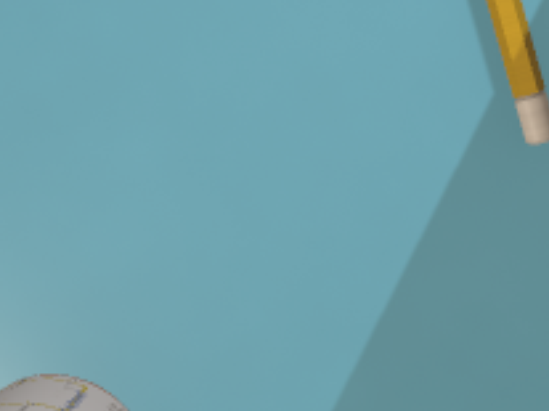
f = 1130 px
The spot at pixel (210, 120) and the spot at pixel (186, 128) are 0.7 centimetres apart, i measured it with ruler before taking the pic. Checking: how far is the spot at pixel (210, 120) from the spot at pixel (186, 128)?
0.7 centimetres.
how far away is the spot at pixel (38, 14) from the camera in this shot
31.3 centimetres.
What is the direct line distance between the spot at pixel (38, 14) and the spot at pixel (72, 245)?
6.3 centimetres.
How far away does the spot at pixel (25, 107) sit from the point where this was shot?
32 centimetres.
